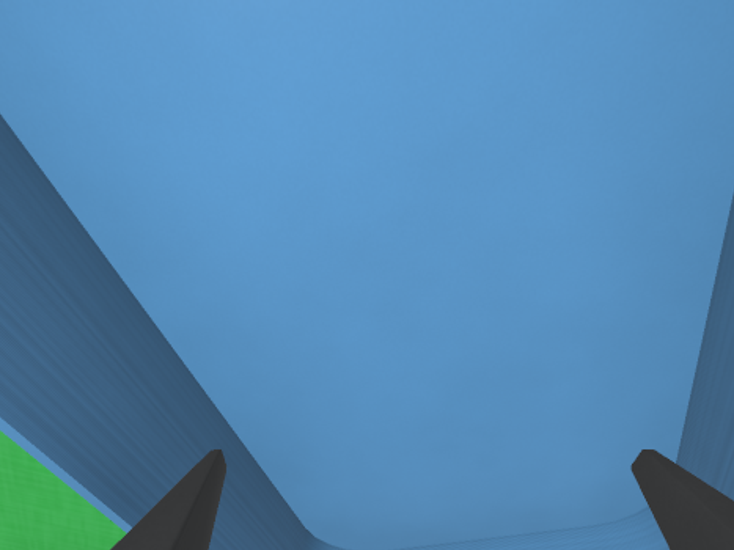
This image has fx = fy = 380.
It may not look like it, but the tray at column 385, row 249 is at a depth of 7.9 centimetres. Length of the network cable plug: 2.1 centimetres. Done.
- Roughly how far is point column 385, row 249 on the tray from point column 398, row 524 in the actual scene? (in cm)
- 10.9 centimetres
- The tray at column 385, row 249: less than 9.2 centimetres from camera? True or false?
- true
